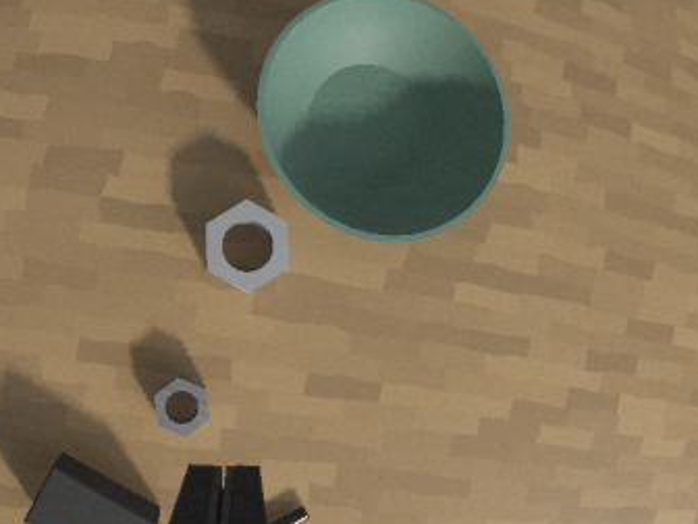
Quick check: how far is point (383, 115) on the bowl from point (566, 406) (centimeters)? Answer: 19.5 cm.
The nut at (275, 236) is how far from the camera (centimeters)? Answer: 31.8 cm.
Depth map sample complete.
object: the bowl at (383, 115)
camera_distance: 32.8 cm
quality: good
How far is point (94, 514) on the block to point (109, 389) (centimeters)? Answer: 5.9 cm.
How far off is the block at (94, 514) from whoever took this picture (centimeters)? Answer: 27.2 cm.
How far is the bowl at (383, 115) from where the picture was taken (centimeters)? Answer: 32.8 cm.
